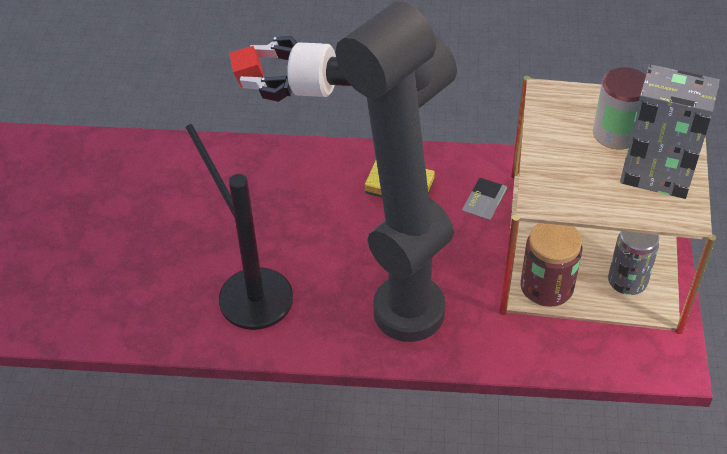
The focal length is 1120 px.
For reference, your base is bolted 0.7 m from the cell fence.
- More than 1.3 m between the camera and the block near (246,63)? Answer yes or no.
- Yes
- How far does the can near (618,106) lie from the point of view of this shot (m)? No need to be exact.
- 1.7 m
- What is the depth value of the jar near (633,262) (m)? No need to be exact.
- 1.8 m
